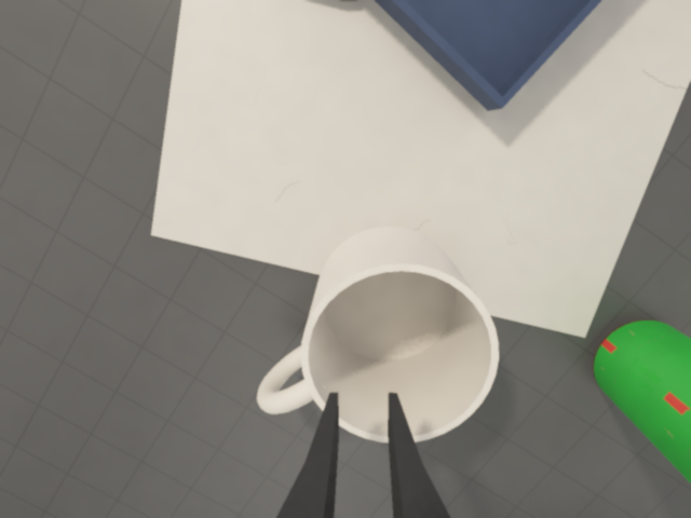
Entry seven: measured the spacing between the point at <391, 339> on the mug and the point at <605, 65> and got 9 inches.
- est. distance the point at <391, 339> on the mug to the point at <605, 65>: 9 inches
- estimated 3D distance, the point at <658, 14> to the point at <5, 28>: 16 inches
